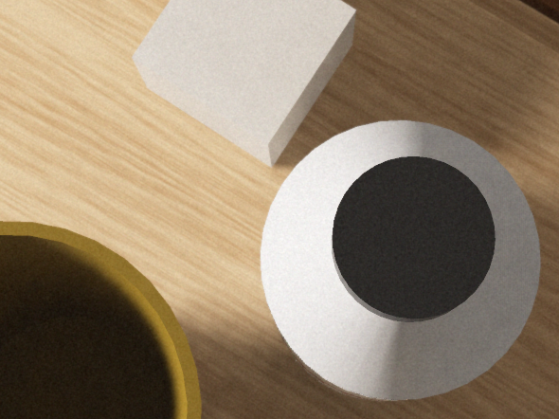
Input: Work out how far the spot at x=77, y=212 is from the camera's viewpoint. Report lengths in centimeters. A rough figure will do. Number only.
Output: 45
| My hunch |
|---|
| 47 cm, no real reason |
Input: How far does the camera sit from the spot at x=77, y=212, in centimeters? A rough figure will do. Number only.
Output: 45
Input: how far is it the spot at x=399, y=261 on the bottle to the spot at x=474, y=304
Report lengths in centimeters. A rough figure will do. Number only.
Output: 3
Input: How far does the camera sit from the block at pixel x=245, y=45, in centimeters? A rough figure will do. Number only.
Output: 42
